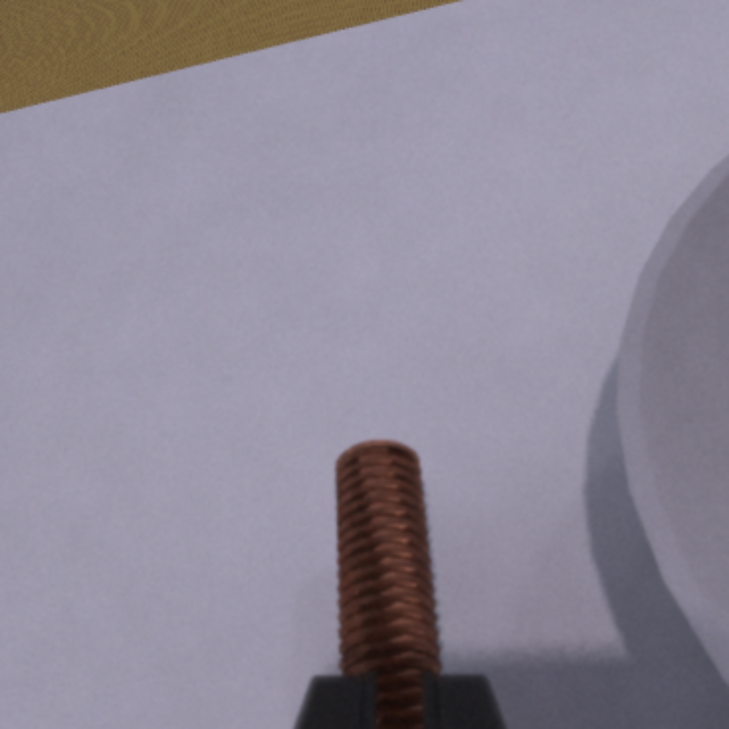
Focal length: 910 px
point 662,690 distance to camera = 14.5 centimetres.
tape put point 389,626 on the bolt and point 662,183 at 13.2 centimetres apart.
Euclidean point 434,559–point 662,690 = 4.6 centimetres.
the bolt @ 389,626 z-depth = 14 centimetres.
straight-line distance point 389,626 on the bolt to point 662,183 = 13.2 centimetres.
